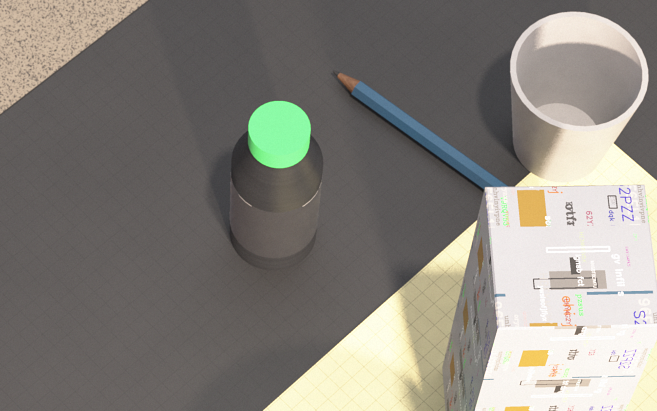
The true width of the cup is 6.8 cm.
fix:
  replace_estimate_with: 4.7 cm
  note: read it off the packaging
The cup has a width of 4.7 cm.
